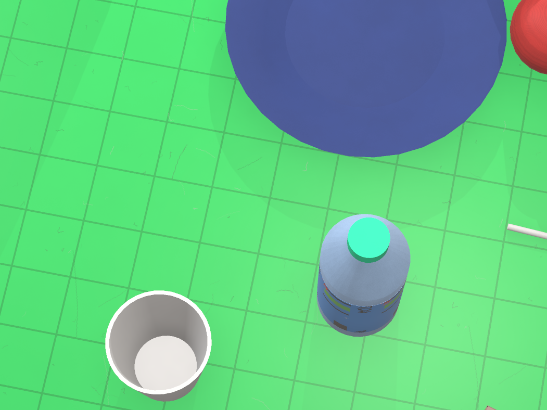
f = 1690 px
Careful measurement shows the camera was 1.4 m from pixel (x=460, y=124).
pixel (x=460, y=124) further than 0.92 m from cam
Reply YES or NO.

YES

